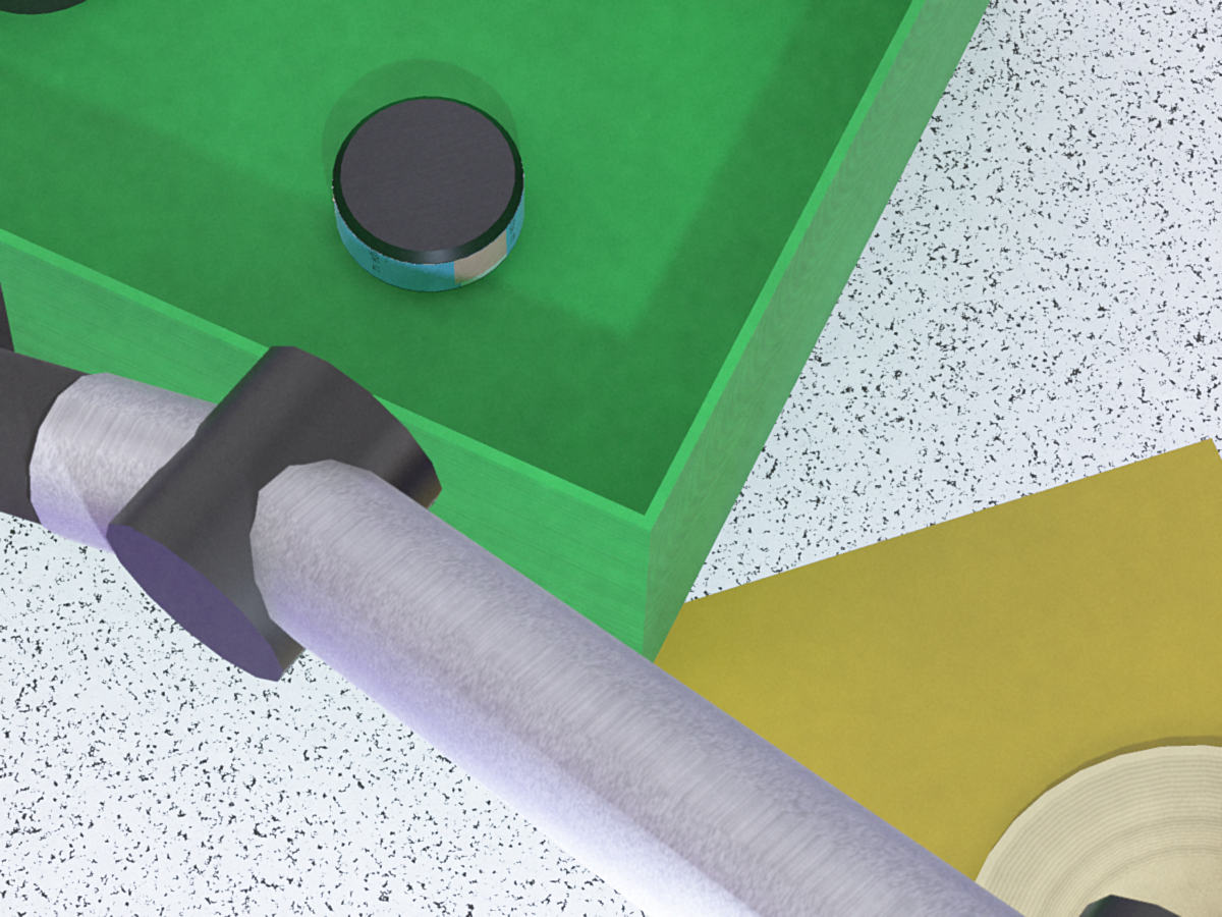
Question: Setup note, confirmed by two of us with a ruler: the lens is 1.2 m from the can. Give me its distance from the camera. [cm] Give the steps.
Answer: Depth ≈ 120.0 cm, as given
Answer: 120.0 cm
